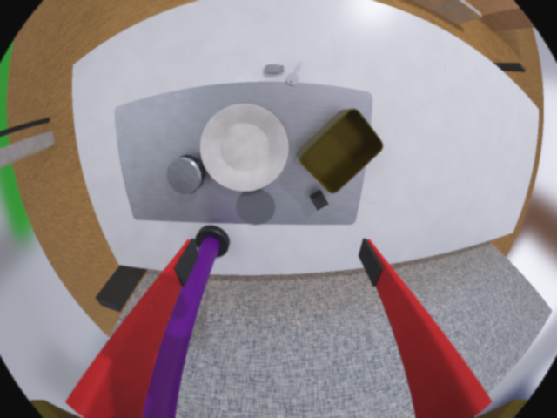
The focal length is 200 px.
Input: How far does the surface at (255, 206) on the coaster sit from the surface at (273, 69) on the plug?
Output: 29.6 cm.
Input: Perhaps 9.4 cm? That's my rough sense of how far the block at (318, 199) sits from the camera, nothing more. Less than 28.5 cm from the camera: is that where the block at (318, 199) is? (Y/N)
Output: N.
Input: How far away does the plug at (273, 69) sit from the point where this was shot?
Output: 30.8 cm.
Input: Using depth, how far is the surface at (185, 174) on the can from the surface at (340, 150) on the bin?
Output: 32.7 cm.
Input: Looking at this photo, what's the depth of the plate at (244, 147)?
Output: 37.9 cm.
